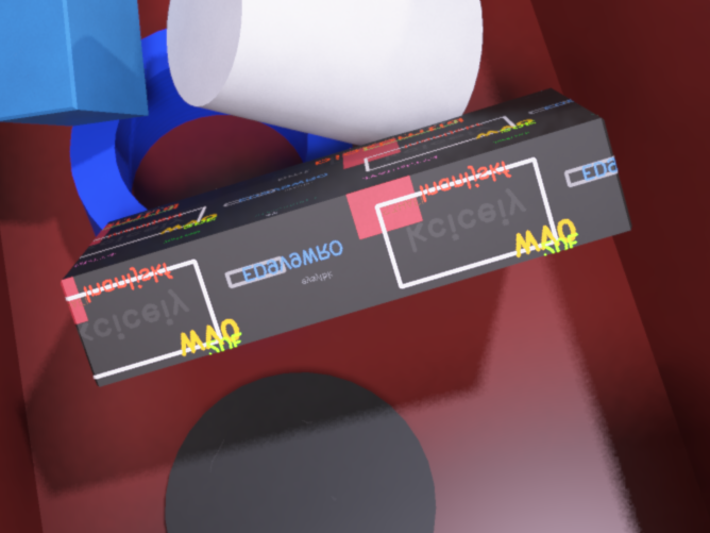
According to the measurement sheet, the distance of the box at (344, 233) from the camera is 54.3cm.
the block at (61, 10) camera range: 63cm
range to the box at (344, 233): 54.3cm
